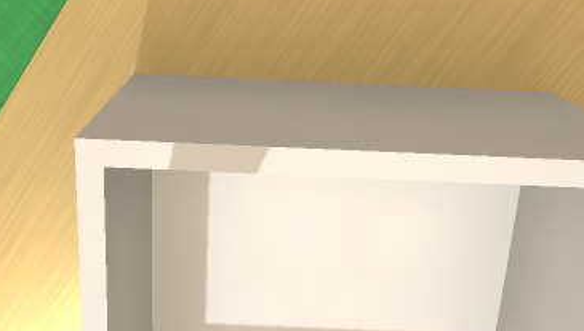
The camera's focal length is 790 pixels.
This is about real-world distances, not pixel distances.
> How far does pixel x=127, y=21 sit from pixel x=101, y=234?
9.7 cm
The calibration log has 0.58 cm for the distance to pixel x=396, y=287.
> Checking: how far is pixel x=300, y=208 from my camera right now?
26.6 cm
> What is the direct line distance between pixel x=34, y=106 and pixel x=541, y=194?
16.4 cm
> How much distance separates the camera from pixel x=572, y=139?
19.5 cm
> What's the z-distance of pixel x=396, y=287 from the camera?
That 0.58 cm doesn't fit this picture. I'd estimate 27.6 cm.
